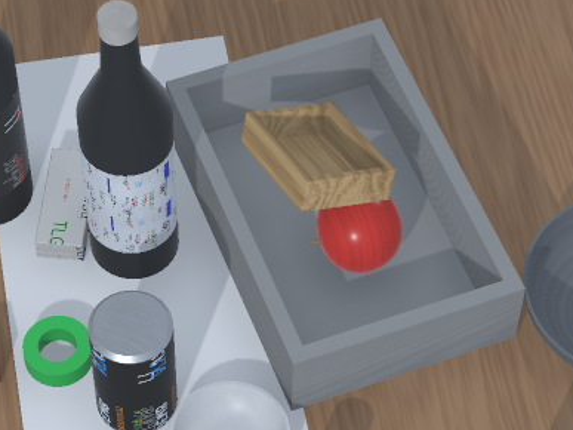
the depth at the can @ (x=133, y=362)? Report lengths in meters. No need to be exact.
The depth of the can @ (x=133, y=362) is 1.6 m.
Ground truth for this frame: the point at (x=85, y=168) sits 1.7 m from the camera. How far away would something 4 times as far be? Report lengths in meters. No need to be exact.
That comes to 6.8 m.
